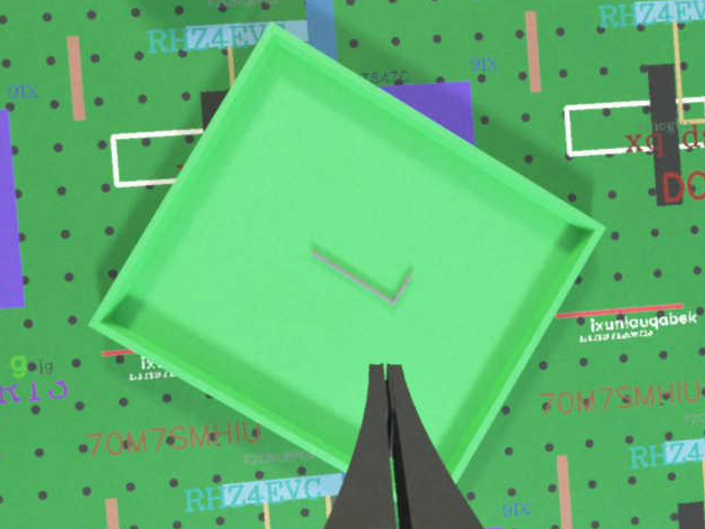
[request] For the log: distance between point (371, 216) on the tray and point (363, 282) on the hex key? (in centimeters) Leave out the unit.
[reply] 4.2
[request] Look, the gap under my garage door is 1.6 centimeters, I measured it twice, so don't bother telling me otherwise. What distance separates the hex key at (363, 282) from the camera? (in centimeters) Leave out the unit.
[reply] 25.3
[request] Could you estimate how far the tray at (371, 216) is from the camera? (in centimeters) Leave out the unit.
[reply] 25.6
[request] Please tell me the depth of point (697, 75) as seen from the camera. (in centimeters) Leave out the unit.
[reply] 26.6
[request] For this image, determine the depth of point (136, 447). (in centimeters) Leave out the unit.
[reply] 25.4
